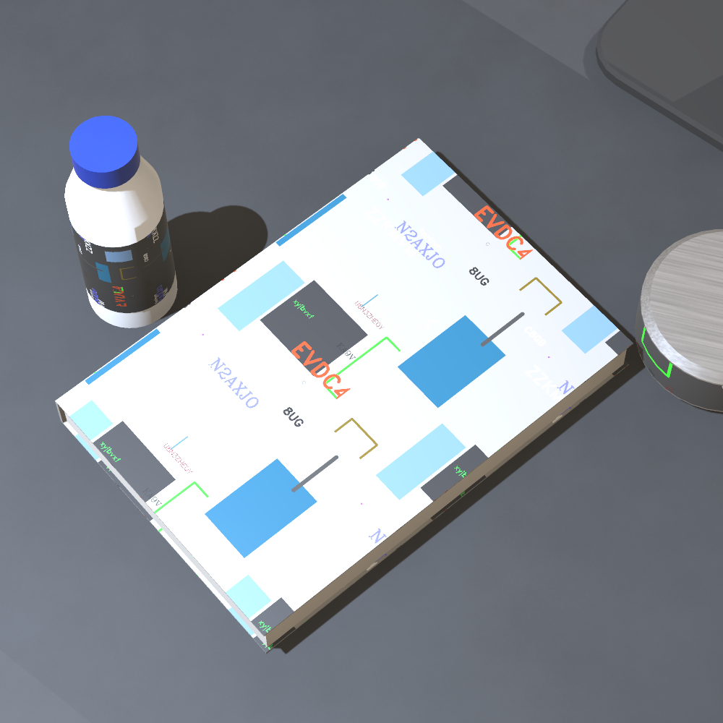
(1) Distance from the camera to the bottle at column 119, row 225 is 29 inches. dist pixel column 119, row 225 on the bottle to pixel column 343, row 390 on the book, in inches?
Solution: 3.8 inches.
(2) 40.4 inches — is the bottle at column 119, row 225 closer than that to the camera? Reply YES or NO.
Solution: YES.
